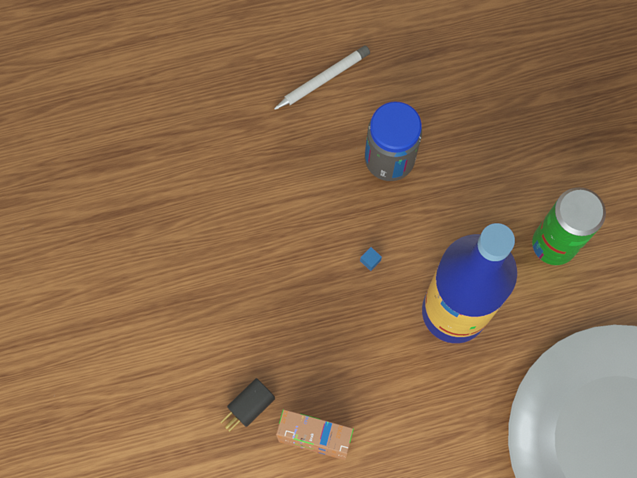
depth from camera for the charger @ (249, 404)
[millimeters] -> 1167 millimetres
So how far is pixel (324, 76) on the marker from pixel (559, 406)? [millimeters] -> 474 millimetres
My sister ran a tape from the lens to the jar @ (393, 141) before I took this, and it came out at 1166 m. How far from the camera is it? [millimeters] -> Roughly 1166 millimetres. The 1166 m figure must have the wrong number or unit.
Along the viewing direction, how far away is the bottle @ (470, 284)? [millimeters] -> 1011 millimetres
